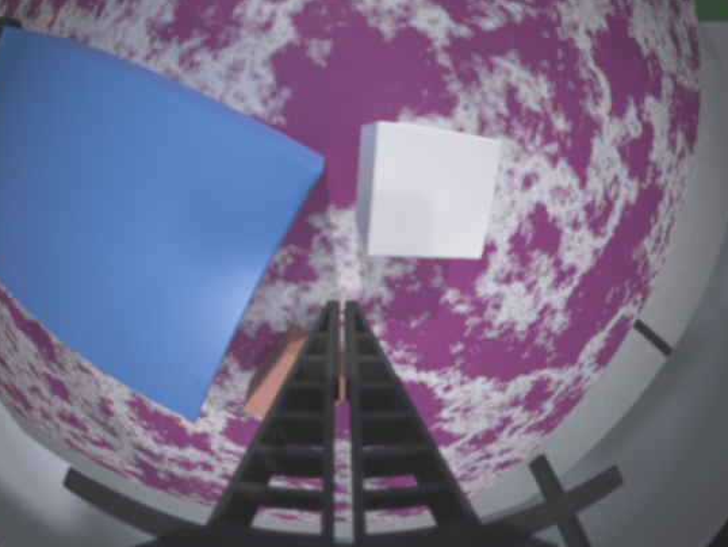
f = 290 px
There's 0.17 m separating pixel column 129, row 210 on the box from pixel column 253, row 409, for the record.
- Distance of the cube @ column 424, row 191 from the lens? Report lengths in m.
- Approximately 0.11 m.
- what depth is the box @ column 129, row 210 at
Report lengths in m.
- Approximately 0.083 m.
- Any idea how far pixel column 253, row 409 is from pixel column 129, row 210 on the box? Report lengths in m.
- 0.17 m.
